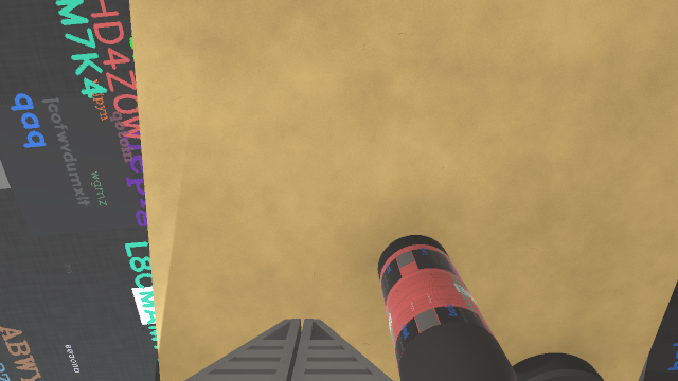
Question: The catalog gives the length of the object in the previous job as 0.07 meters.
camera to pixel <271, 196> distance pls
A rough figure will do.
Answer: 0.26 meters

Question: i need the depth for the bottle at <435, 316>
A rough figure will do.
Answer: 0.19 meters

